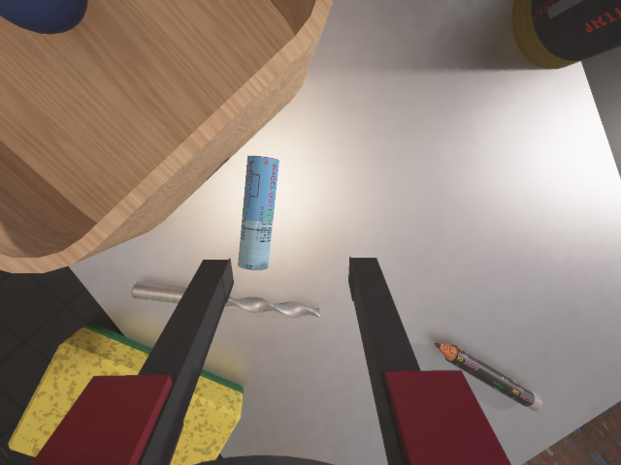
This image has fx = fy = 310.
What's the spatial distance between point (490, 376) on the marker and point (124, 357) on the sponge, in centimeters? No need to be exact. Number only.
24
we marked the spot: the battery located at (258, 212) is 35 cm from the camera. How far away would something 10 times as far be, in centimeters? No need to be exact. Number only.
350
